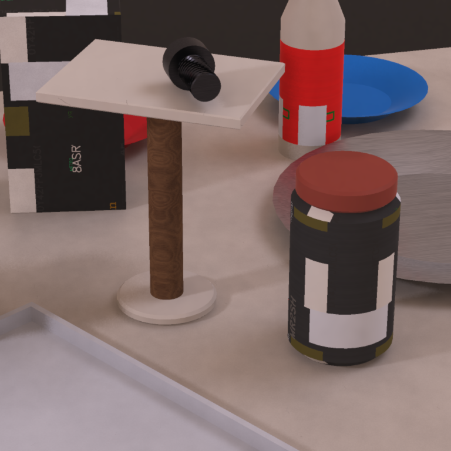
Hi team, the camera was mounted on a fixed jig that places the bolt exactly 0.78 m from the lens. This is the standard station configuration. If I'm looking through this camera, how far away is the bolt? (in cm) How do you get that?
Depth = 78.0 cm (given)
There's nothing to calculate: the depth is 78.0 cm.
